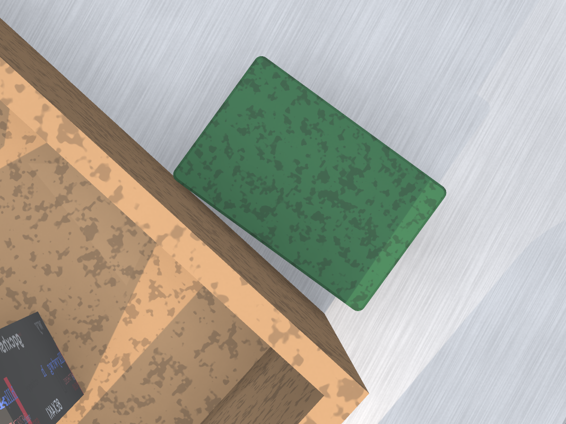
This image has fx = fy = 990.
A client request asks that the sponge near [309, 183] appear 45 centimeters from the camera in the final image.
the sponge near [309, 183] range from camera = 35.9 centimeters
